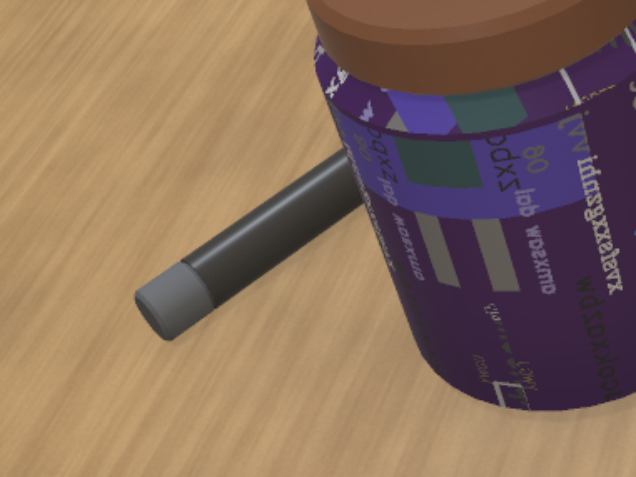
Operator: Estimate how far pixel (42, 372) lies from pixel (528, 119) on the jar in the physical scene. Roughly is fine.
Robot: My estimate is 17 cm.
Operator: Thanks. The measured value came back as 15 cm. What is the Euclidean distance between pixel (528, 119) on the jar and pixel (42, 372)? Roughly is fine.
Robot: It comes to 15 cm.
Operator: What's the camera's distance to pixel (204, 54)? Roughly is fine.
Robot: Depth: 42 cm.
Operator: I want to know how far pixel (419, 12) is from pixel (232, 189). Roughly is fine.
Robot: It comes to 14 cm.
